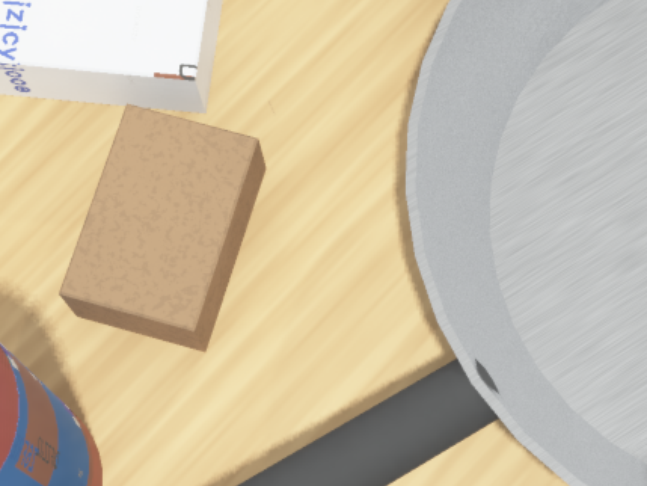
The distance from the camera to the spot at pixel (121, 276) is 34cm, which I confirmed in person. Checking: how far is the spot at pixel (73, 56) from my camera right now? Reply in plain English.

Depth: 35.8cm.

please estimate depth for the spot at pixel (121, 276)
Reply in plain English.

Depth: 34cm.

